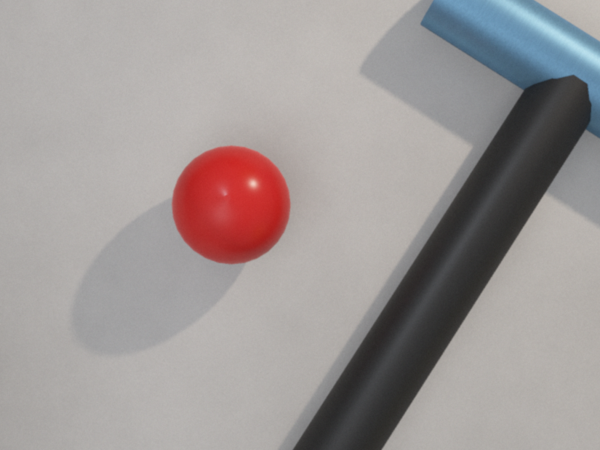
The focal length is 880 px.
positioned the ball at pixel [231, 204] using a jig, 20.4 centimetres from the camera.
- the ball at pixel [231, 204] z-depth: 20.4 centimetres
